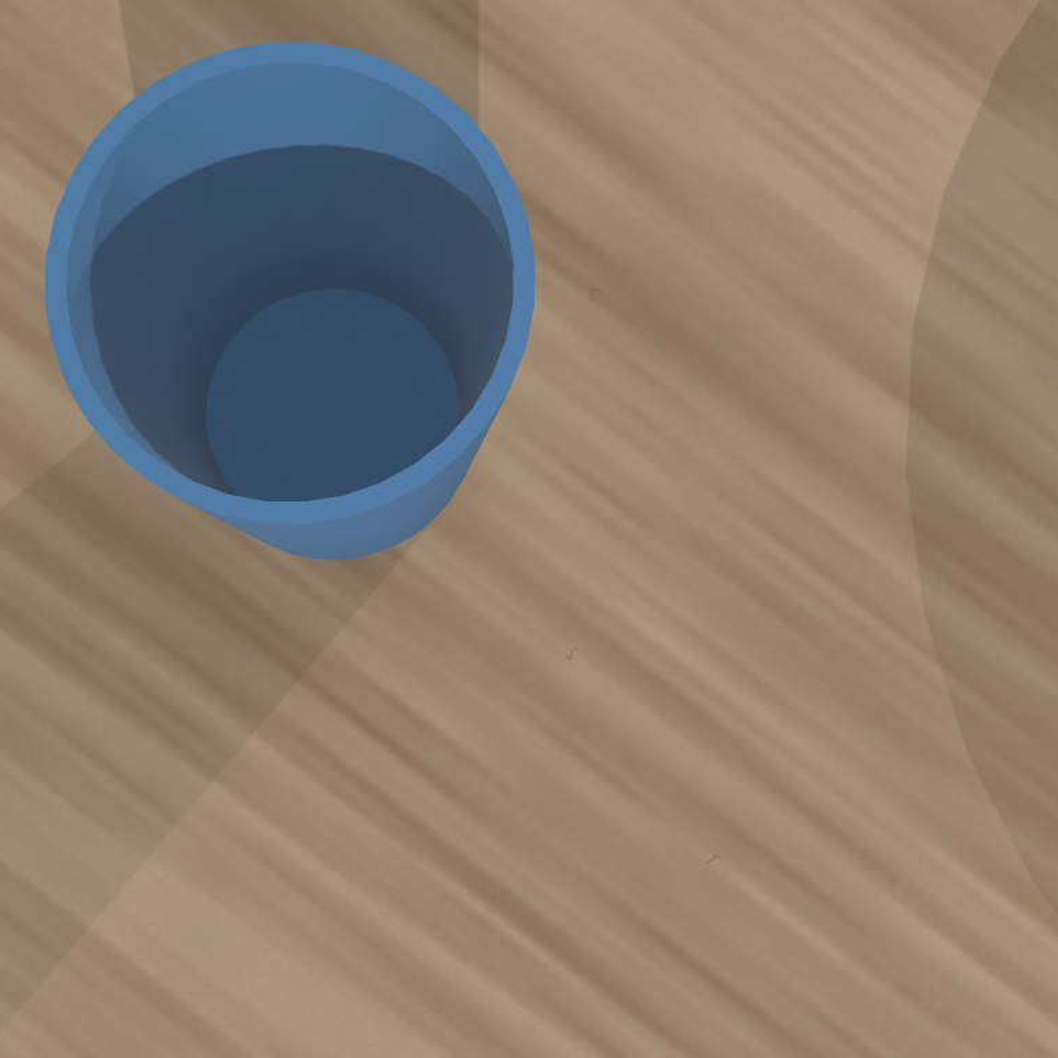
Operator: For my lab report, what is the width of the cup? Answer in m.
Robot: 0.068
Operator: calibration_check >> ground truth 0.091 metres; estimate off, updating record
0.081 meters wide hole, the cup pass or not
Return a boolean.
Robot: false
